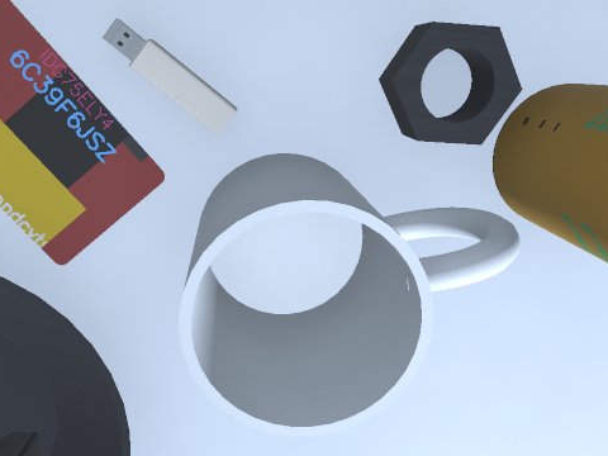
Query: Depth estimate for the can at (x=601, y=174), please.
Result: Looks like 162 millimetres.
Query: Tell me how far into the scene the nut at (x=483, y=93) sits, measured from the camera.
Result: 213 millimetres or so.
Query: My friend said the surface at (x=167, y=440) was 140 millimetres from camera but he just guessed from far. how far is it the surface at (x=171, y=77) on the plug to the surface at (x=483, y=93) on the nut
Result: Looks like 107 millimetres.
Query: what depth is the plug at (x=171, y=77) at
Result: Depth: 201 millimetres.
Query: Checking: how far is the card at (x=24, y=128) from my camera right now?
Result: 210 millimetres from the camera.
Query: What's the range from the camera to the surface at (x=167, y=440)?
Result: The camera is 249 millimetres from the surface at (x=167, y=440).
